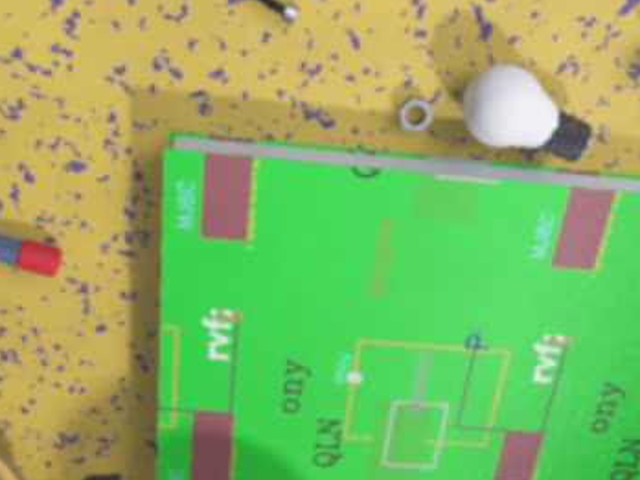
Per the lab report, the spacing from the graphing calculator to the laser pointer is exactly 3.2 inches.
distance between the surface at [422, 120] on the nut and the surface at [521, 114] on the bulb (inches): 1.4
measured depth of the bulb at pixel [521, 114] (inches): 10.3
